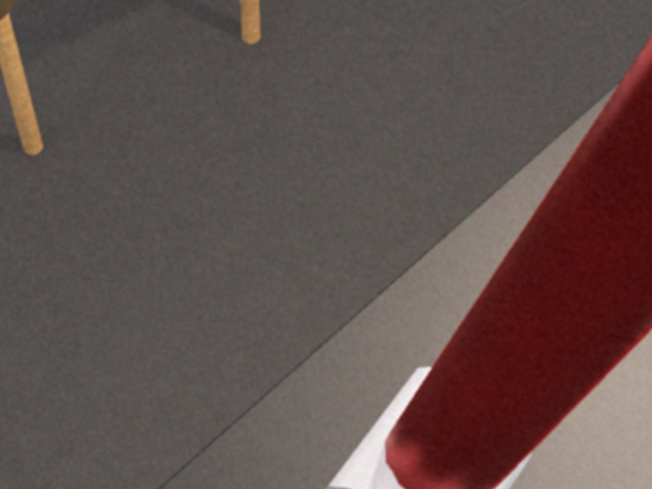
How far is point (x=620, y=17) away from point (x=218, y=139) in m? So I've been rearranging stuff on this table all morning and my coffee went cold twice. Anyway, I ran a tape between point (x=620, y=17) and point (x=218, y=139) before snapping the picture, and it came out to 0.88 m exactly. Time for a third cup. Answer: 0.88 m
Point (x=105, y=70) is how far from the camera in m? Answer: 2.8 m
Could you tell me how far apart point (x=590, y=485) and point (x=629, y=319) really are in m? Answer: 0.52 m
